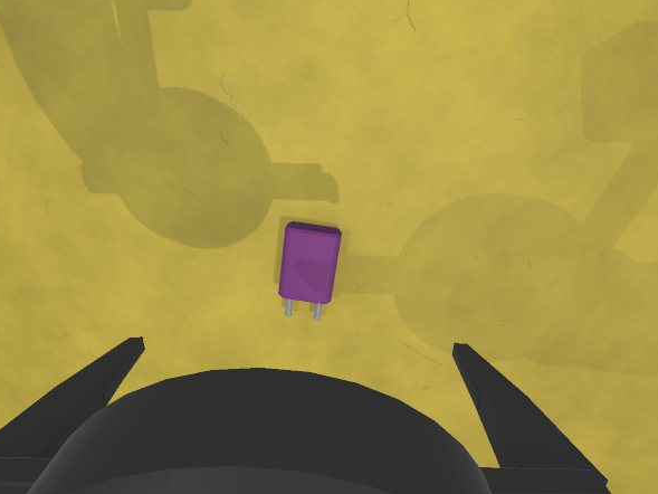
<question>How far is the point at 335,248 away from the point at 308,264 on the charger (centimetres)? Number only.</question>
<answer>1.9</answer>
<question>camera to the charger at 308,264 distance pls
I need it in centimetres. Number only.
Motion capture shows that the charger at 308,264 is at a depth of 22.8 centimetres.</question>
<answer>22.8</answer>
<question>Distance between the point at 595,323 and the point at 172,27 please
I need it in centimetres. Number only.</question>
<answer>31.1</answer>
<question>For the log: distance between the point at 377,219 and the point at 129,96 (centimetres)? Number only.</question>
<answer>16</answer>
